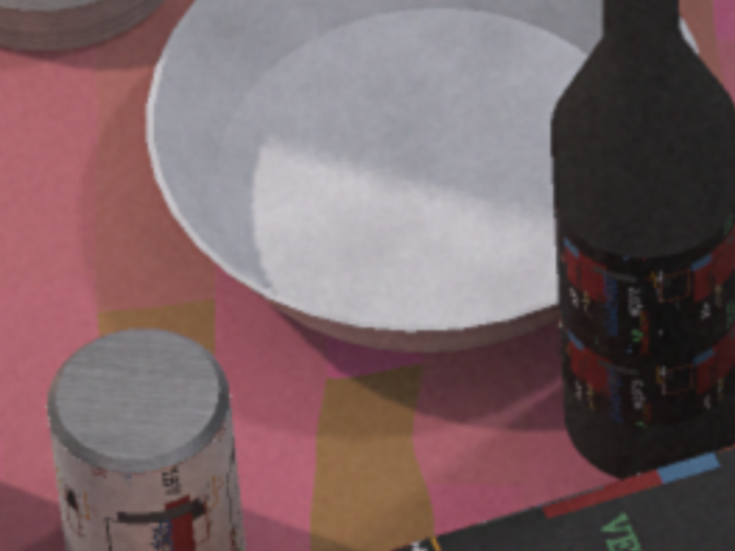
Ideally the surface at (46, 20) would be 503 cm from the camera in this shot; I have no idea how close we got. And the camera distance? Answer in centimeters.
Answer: 326 cm
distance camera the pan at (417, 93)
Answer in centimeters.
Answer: 325 cm
